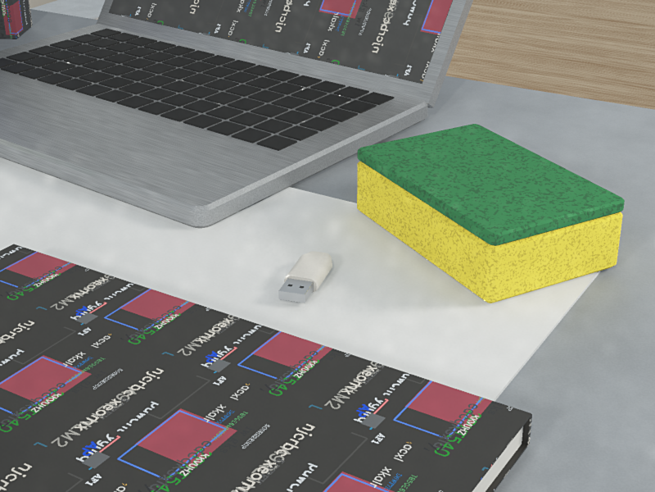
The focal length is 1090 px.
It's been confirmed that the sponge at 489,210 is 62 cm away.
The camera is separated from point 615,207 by 63 cm.
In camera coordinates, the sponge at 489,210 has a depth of 62 cm.
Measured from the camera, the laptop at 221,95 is 89 cm away.
